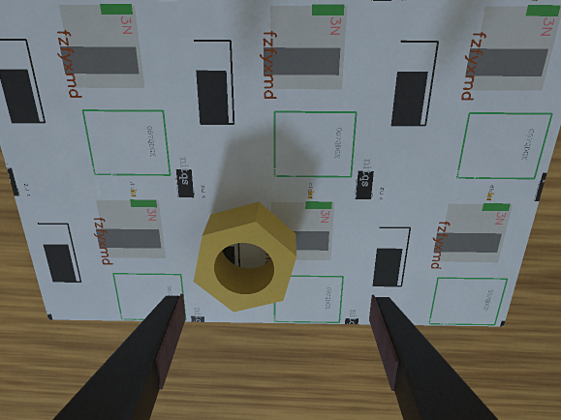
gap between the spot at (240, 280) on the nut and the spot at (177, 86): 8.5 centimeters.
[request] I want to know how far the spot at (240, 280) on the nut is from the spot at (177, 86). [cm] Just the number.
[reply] 8.5
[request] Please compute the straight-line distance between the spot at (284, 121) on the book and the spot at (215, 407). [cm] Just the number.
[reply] 17.5
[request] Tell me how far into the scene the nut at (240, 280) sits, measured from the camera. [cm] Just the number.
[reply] 18.4
